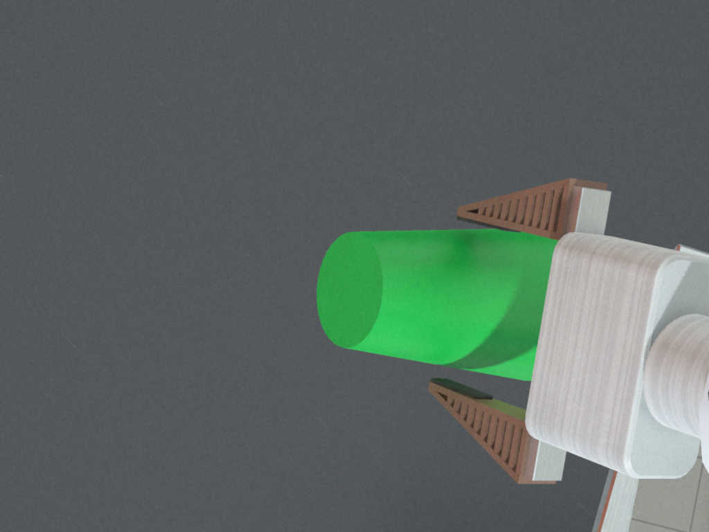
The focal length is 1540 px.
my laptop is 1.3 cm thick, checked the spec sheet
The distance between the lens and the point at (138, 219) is 173.2 cm.
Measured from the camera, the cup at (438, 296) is 66.2 cm away.
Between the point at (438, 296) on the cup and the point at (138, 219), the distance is 110.8 cm.
